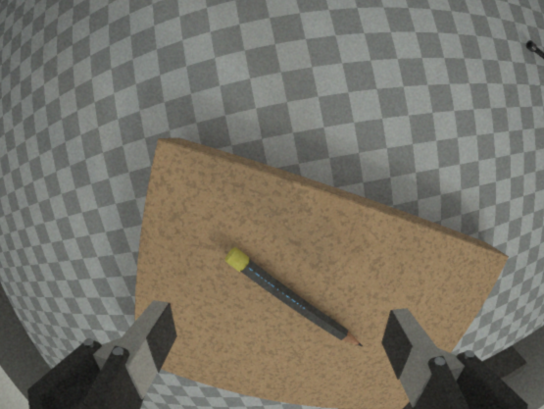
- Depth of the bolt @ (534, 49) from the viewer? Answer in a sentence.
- Seen from the camera, the bolt @ (534, 49) lies at a depth of 0.115 m.
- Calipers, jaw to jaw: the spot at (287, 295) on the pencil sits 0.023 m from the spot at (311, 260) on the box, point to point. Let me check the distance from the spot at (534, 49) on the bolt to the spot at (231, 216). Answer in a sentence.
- The straight-line distance between the spot at (534, 49) on the bolt and the spot at (231, 216) is 0.273 m.
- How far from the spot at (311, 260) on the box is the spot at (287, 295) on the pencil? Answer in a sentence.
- Going straight from the spot at (287, 295) on the pencil to the spot at (311, 260) on the box covers 0.023 m.
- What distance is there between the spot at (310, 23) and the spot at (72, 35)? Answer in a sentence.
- The spot at (310, 23) and the spot at (72, 35) are 0.184 m apart.
